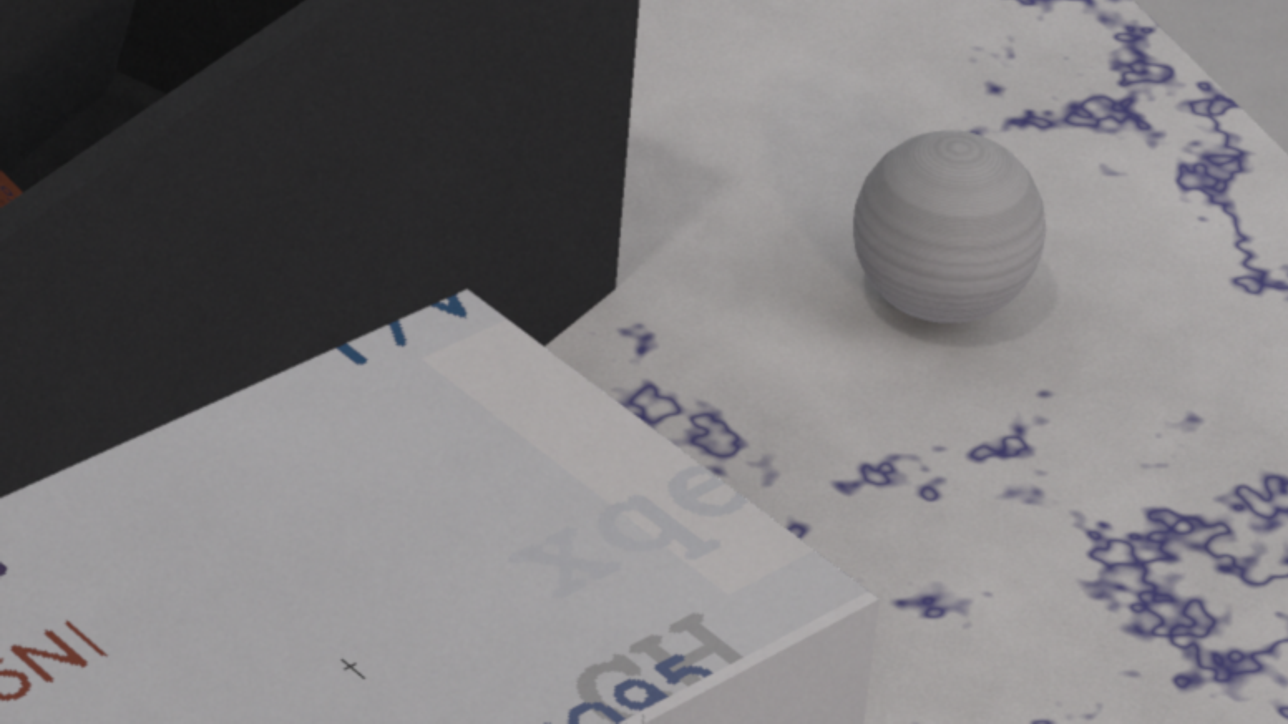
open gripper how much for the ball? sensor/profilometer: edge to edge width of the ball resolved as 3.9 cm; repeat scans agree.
3.9 cm
